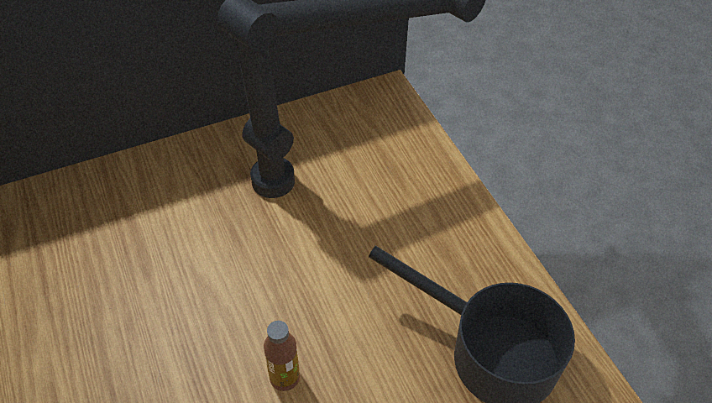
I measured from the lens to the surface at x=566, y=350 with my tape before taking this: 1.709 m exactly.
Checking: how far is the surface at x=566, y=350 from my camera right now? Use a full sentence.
The camera depth at the surface at x=566, y=350 is 1.709 m.

